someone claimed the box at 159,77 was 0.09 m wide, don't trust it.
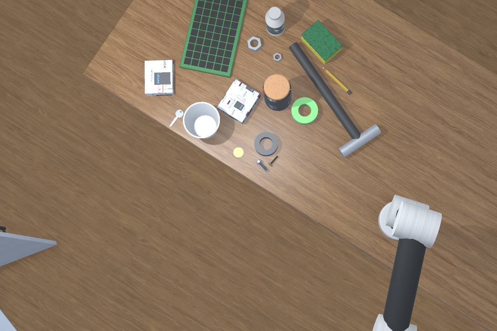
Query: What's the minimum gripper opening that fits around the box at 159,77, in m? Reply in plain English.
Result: The width across the box at 159,77 works out to 0.07 m.
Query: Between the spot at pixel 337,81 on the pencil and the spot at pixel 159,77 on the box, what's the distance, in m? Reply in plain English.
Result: The straight-line distance between the spot at pixel 337,81 on the pencil and the spot at pixel 159,77 on the box is 0.44 m.
